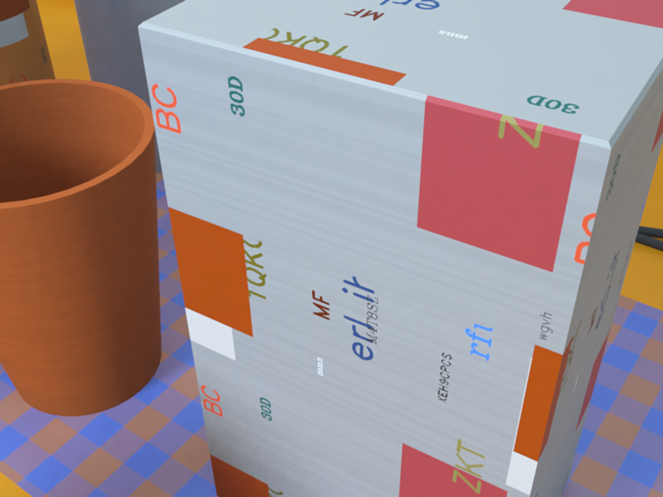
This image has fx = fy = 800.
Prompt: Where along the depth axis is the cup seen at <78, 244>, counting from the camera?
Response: 24 cm

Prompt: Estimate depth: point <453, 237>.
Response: 15 cm

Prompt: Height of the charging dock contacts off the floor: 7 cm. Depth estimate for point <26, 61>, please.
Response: 43 cm

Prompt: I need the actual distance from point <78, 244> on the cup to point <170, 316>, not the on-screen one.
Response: 10 cm

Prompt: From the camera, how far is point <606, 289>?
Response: 18 cm

